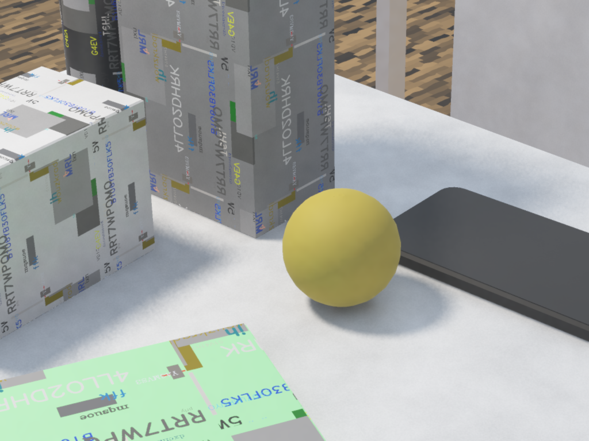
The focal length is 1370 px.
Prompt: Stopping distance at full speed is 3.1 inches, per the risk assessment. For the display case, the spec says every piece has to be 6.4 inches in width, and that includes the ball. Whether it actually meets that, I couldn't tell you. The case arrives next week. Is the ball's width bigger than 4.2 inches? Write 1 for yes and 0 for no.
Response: 0

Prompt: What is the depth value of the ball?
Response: 23.6 inches

